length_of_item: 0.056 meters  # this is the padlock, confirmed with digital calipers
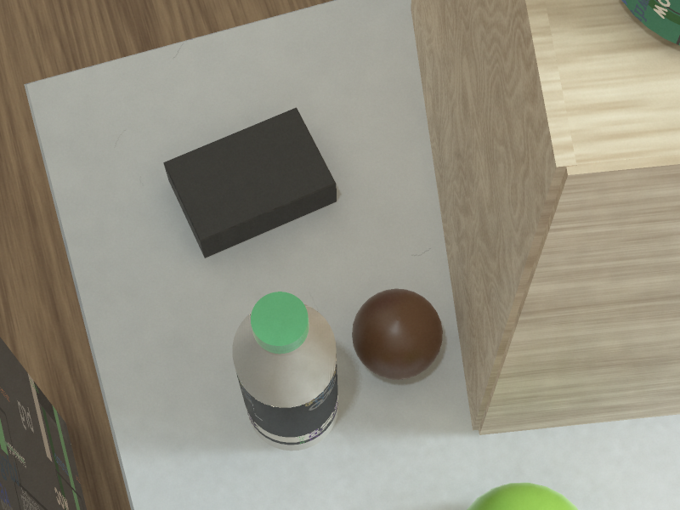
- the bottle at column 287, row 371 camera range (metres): 0.706
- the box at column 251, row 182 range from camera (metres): 0.865
